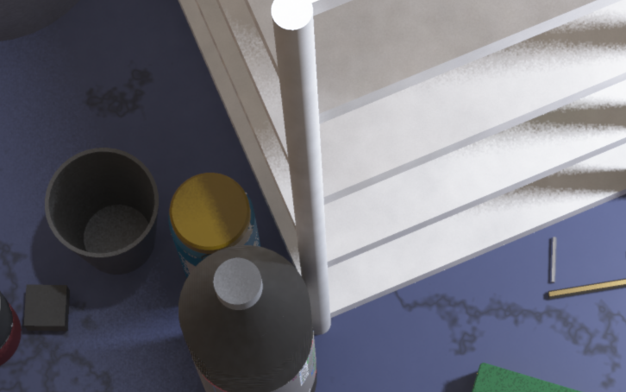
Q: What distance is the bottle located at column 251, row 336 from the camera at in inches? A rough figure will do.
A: I'd say 50 inches.
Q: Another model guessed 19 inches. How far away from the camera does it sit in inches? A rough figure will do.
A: Estimated at 50 inches.
